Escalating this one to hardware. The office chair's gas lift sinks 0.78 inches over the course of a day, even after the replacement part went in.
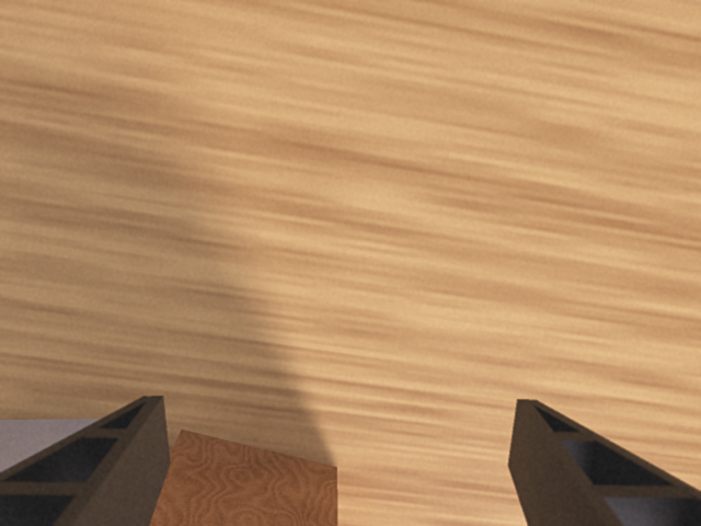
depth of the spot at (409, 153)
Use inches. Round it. Approx. 7 inches
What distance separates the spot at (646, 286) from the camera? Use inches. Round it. Approx. 8 inches
